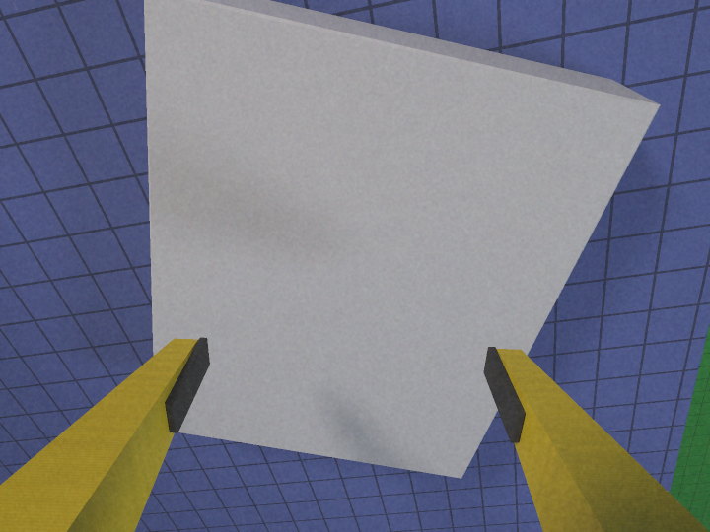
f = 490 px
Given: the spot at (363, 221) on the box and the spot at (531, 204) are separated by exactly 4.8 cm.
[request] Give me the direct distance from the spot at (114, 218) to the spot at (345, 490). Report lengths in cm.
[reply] It comes to 18.5 cm.
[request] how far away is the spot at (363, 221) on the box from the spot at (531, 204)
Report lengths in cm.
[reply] It's 4.8 cm.
